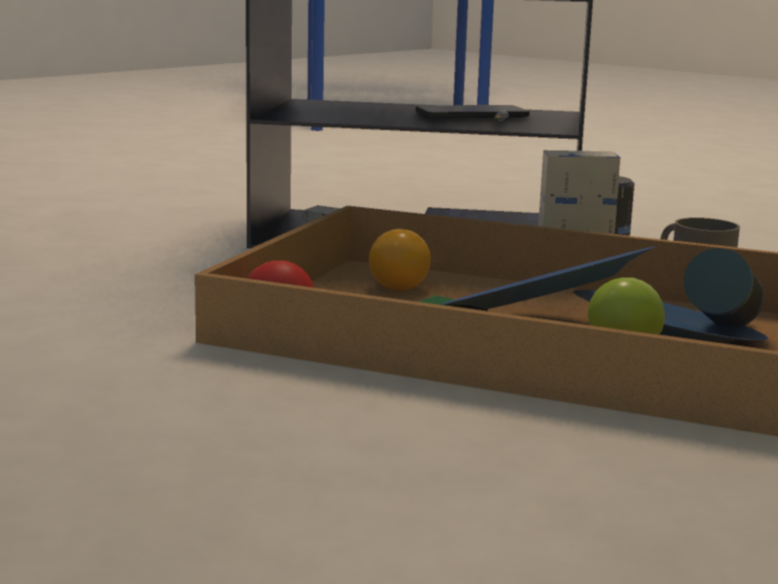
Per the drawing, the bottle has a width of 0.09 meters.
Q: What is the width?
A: 0.09 meters.
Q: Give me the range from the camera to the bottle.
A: About 1.69 meters.
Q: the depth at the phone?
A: About 2.34 meters.
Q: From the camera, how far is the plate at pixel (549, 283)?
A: About 1.64 meters.
